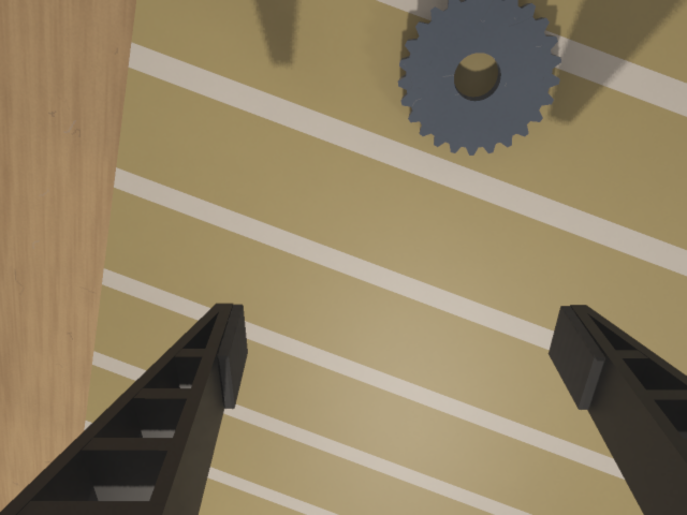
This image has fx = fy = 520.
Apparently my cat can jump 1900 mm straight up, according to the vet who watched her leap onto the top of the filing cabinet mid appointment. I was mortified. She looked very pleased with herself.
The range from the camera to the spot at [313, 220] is 167 mm.
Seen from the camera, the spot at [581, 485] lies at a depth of 197 mm.
